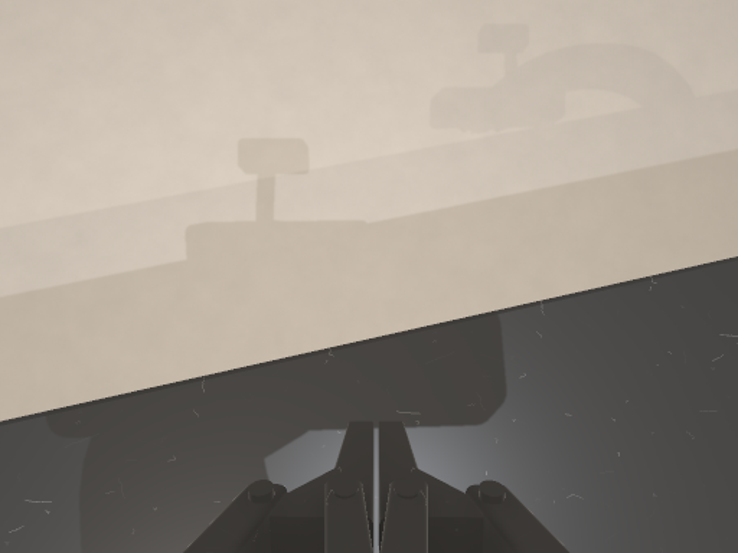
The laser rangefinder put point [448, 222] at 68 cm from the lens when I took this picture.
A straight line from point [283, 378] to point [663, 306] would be 13.5 cm long.
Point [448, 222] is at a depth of 68 cm.
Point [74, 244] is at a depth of 64.5 cm.
